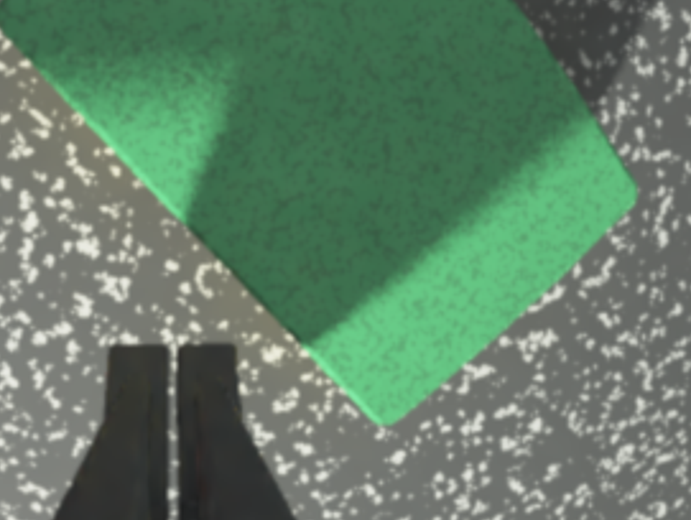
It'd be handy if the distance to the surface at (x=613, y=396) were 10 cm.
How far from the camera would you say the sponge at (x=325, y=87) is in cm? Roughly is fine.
Roughly 10 cm from the viewpoint.
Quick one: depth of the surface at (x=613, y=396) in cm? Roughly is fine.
16 cm.
